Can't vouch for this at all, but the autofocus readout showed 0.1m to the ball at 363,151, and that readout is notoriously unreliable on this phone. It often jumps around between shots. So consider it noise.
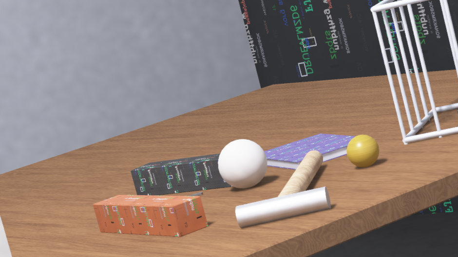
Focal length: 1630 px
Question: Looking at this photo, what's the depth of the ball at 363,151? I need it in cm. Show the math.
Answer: Real size ≈ 4.1 cm
Opposite edges: (347, 151), (378, 151)
Size in pixels = 378 − 347 = 31 px
Depth = focal length × real size ÷ size in pixels = 1630 × 4.1 ÷ 31 = 215.6 cm
